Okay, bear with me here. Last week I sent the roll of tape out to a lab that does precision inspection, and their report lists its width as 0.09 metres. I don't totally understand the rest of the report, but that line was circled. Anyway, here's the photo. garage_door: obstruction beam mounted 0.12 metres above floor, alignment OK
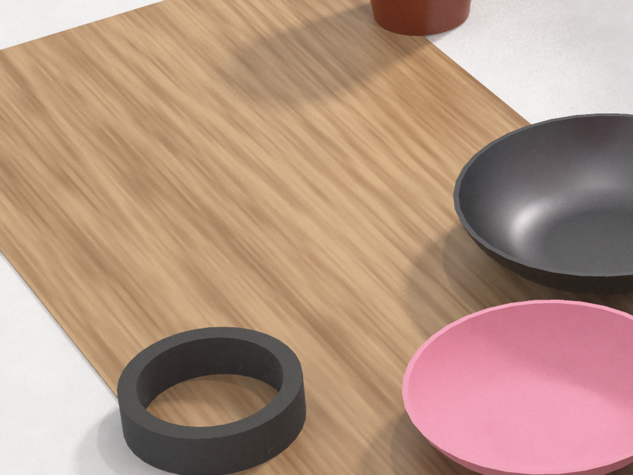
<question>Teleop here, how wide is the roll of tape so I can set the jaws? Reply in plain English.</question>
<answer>0.09 metres wide.</answer>
